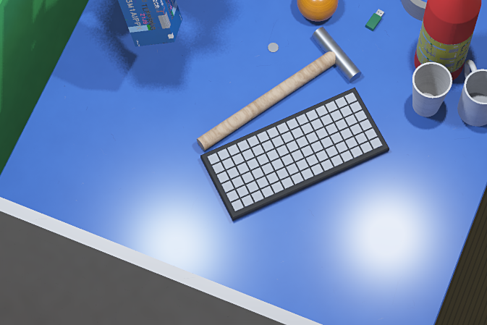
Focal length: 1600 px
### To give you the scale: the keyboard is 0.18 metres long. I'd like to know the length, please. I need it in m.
0.18

